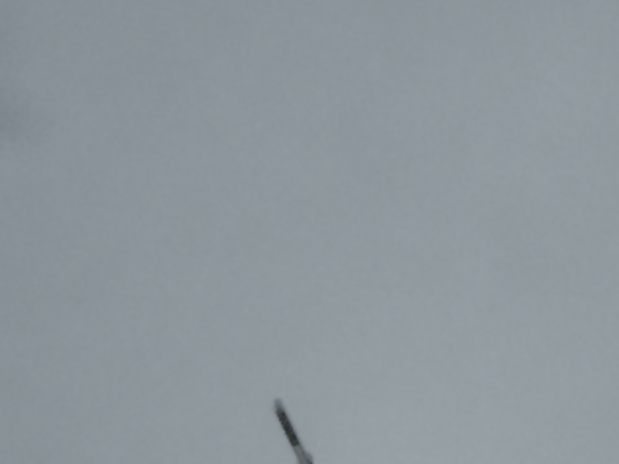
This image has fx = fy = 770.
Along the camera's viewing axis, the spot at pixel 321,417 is 274 millimetres out.
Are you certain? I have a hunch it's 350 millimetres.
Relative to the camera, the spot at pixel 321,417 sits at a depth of 274 millimetres.
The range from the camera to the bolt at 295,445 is 273 millimetres.
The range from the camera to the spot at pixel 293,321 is 262 millimetres.
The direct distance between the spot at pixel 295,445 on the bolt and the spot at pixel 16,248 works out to 116 millimetres.
